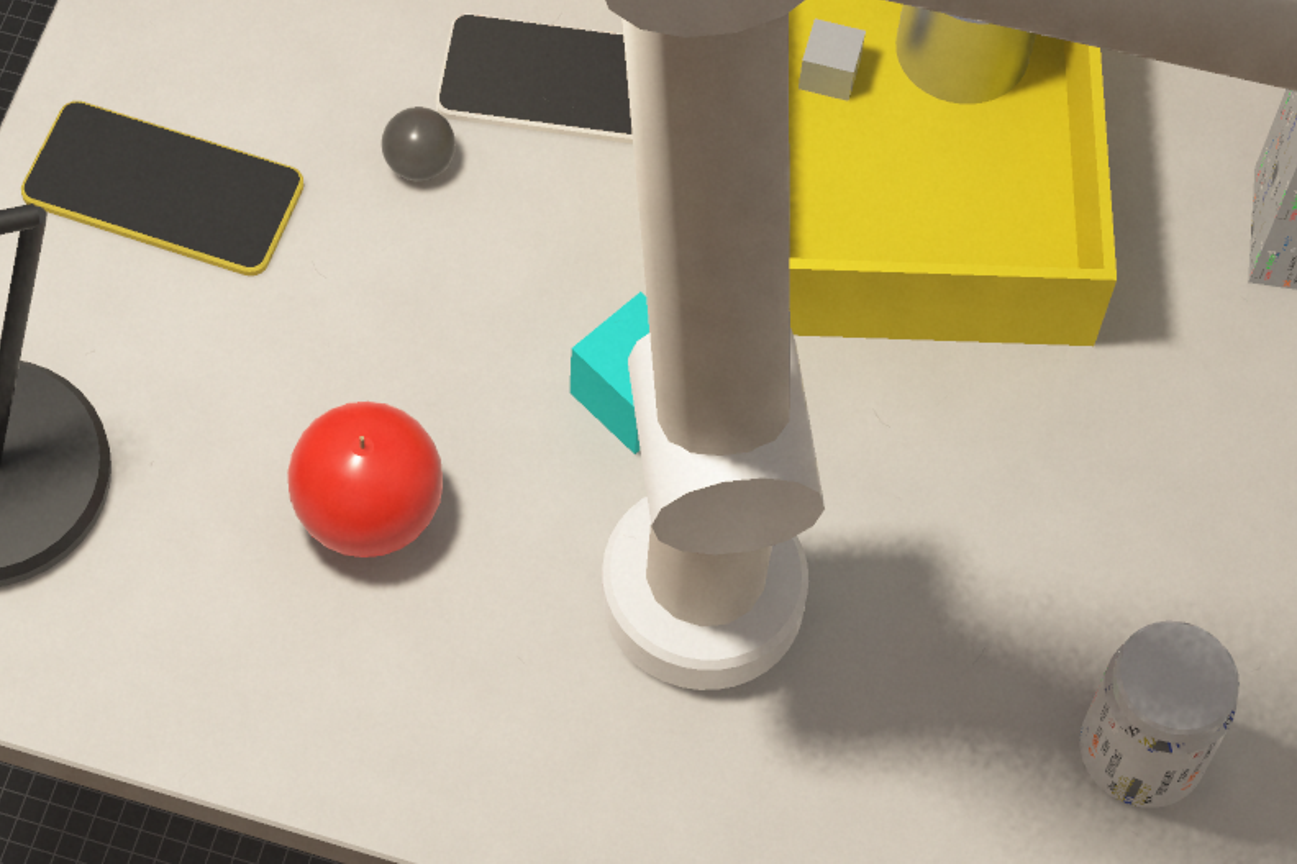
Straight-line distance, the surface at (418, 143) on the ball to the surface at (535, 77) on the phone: 0.1m.
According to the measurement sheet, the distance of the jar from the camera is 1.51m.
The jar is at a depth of 1.51m.
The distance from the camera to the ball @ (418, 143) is 1.76m.
